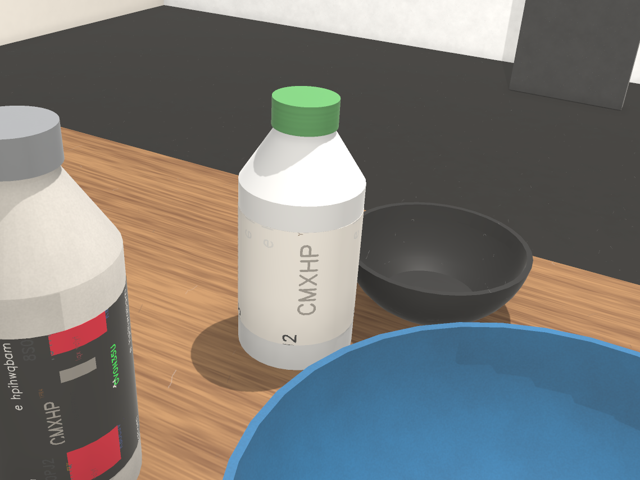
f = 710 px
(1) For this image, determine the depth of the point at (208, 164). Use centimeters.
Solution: Around 215 cm.
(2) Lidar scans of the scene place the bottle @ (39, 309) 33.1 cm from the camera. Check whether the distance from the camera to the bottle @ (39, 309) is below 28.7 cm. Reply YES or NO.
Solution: NO
